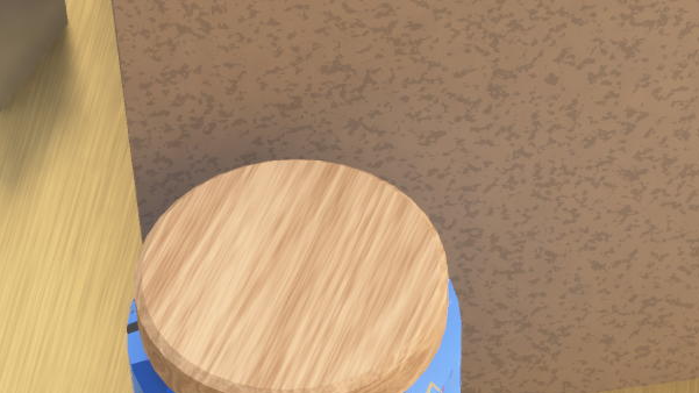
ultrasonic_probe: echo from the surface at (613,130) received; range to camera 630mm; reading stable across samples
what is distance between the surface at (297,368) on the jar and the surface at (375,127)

77mm.

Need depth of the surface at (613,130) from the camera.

630mm.

